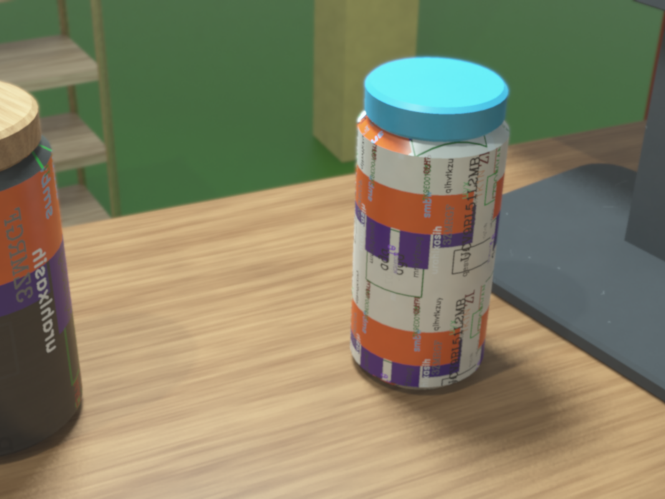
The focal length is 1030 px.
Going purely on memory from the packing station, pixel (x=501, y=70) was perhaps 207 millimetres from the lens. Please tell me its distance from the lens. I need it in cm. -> ~336 cm.
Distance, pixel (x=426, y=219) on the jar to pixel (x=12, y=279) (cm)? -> ~16.5 cm.
